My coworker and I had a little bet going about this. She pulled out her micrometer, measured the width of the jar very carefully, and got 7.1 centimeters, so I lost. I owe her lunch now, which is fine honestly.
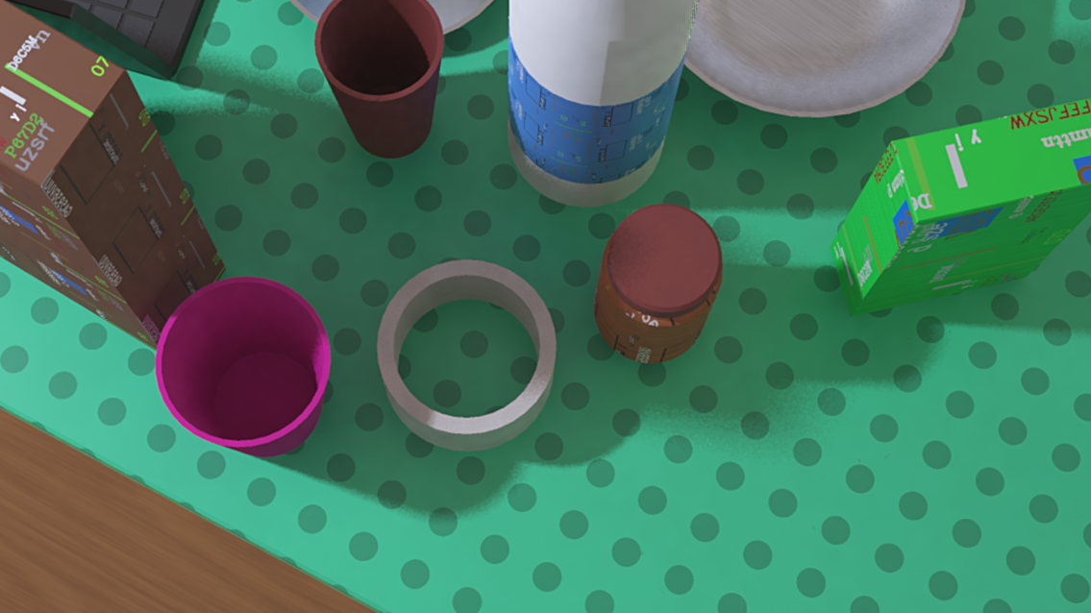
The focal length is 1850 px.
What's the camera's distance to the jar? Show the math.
Real size = 7.1 cm (given)
Endpoints: (601, 261), (712, 305)
Apparent size = sqrt((712 - 601)^2 + (305 - 261)^2) = 119 px
Distance = focal length * real size / apparent size = 1850 * 7.1 / 119 = 110.4 cm
